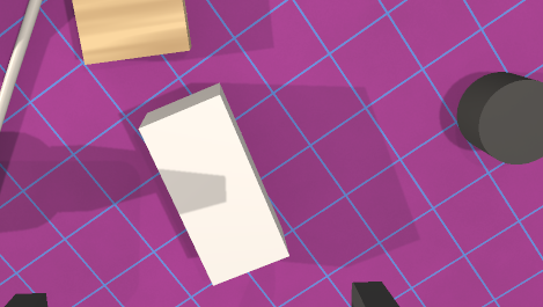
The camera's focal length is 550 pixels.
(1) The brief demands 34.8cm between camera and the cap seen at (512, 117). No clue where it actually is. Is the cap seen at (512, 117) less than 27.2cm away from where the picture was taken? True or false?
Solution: true
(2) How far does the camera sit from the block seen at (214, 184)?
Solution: It's 22.4cm away.
